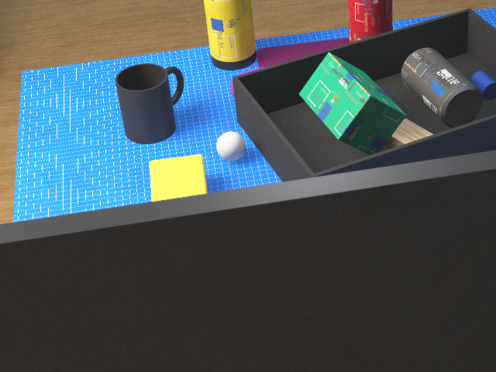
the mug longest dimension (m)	0.11
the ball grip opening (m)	0.04
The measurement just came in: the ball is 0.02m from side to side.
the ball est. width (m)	0.02
